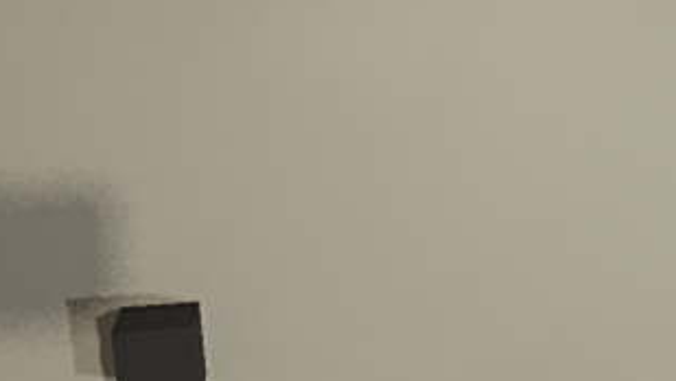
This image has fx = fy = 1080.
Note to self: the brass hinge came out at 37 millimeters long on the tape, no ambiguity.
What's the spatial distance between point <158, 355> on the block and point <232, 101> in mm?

99 millimeters

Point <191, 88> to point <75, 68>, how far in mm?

44 millimeters

